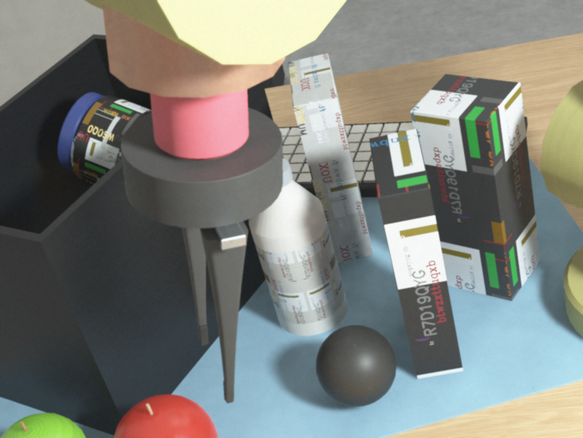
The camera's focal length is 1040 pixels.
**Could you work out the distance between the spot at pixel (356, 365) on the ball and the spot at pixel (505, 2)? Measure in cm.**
261.9

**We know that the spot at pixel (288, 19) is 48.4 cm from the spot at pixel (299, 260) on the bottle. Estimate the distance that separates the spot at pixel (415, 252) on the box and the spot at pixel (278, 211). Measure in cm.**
14.1

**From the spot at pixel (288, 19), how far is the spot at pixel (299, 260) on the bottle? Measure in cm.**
48.4

